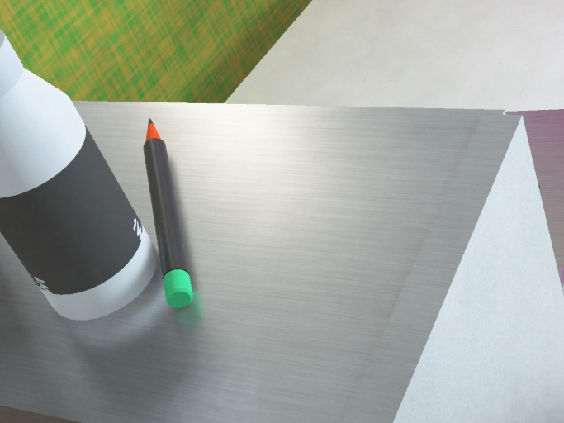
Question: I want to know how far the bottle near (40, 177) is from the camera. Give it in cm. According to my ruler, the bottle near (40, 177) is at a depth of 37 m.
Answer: It looks closer to 37.1 cm, so I'd double-check that 37 m.

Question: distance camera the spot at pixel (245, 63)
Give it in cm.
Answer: The camera is 126.9 cm from the spot at pixel (245, 63).

